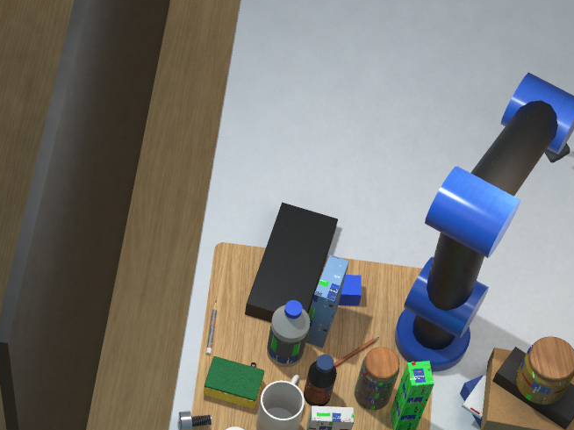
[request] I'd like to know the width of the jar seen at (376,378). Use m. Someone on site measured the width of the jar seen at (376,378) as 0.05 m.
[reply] 0.05 m
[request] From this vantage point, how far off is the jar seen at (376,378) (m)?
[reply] 2.17 m
